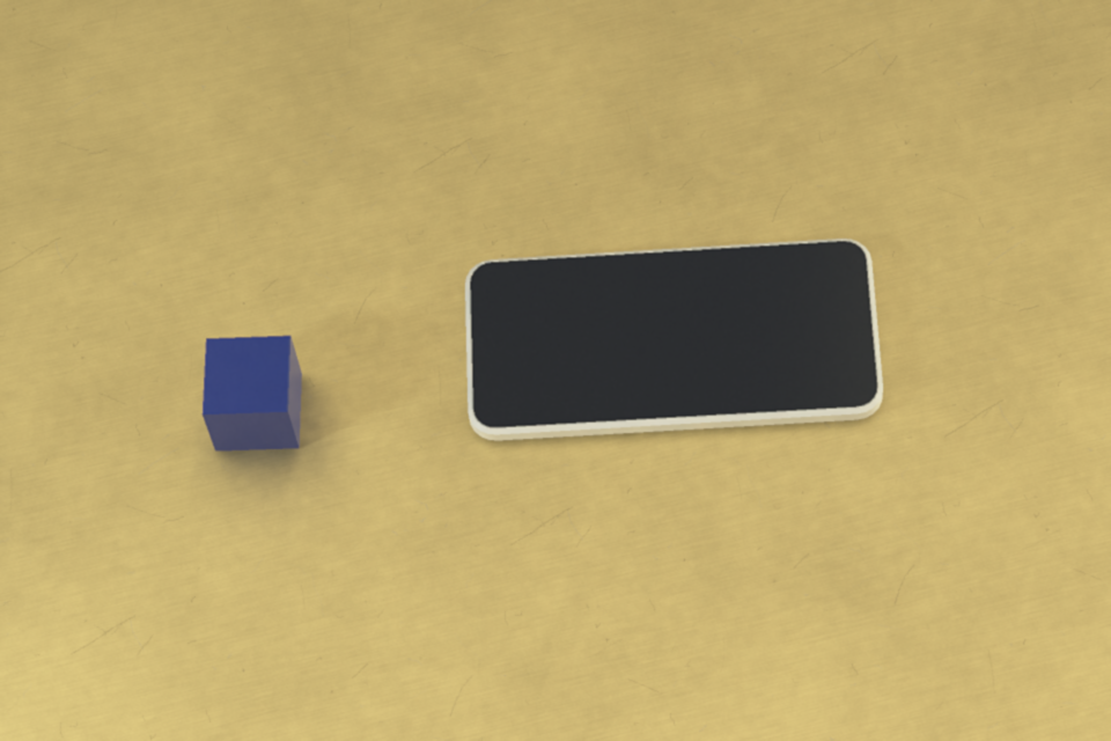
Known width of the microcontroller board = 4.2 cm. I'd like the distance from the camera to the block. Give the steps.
Real span ≈ 3.6 cm
Endpoints: (204, 393), (300, 393)
Span in the image = 300 - 204 = 96 px
Focal length ≈ 3230 px
Distance = focal length × real span / span in the image = 3230 × 3.6 / 96 = 121.1 cm
